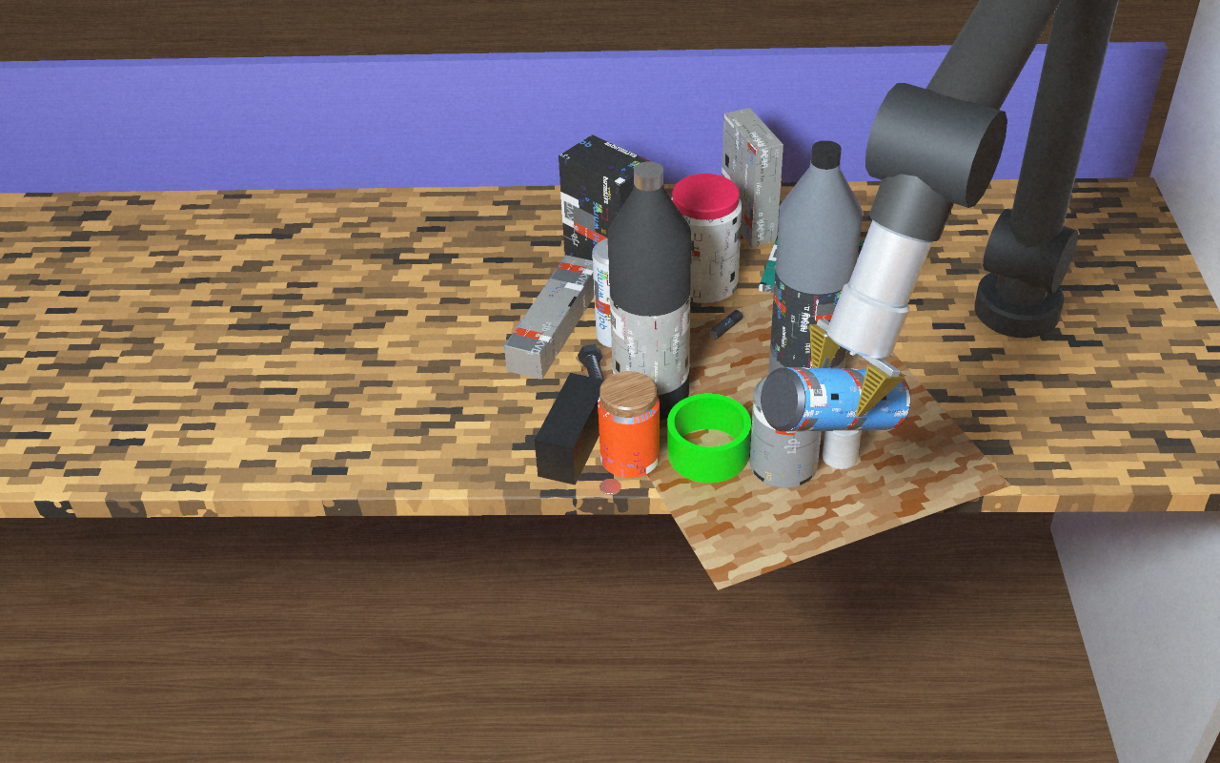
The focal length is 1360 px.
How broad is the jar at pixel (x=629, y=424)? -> About 6.4 centimetres.
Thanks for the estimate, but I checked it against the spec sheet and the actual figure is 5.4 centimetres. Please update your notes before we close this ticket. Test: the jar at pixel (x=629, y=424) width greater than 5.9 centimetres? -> No.
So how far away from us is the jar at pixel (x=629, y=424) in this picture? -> About 120.8 centimetres.
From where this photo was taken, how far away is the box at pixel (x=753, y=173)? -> About 145.5 centimetres.
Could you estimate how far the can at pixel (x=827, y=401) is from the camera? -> About 94.7 centimetres.
